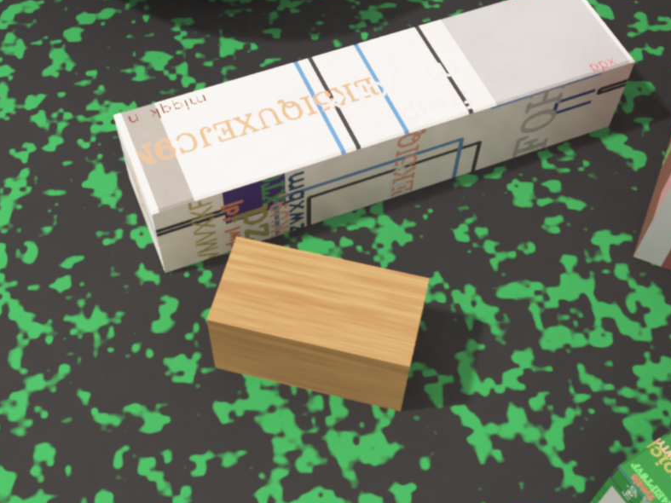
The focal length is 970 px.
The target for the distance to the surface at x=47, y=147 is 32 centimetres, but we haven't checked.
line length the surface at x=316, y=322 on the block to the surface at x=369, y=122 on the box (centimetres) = 8
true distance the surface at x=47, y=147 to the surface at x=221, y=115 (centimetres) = 8
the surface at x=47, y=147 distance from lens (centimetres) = 36
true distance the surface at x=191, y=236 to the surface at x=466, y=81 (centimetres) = 11
